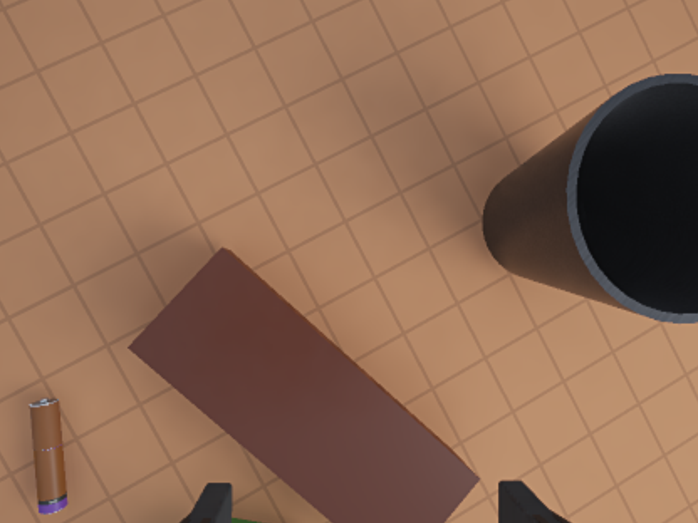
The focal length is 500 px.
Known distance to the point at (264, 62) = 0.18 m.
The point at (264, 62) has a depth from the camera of 0.18 m.
